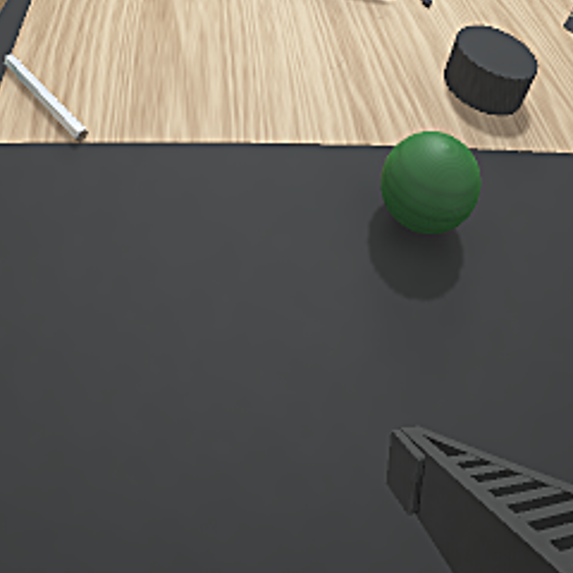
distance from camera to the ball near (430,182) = 20.7 centimeters
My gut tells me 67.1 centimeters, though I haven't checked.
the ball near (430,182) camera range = 20.7 centimeters
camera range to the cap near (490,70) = 26.7 centimeters
